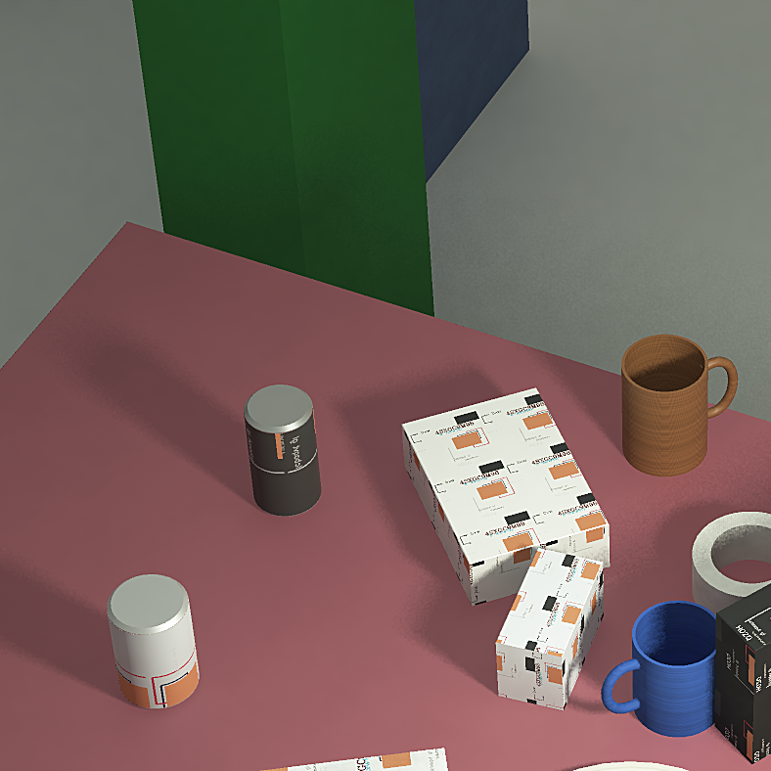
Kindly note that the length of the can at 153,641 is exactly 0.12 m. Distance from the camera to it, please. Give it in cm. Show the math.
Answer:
True span = 12.0 cm (from the question)
Opposite edges: (142, 576), (164, 707)
Apparent span = sqrt((164 - 142)^2 + (707 - 576)^2) = 133 px
Focal length ≈ 3420 px
Depth = focal length * true span / apparent span = 3420 * 12.0 / 133 = 308.6 cm
